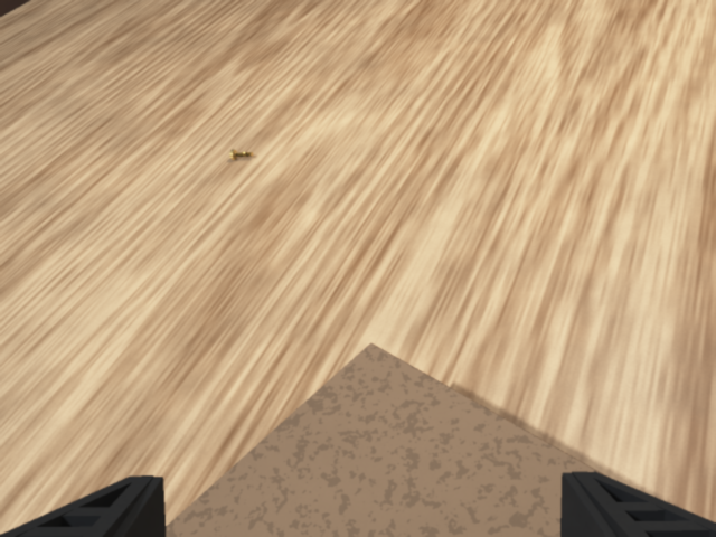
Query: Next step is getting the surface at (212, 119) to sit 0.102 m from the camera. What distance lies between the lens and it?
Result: Maybe 0.562 m.
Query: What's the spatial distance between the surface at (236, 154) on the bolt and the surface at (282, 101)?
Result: It's about 0.087 m.
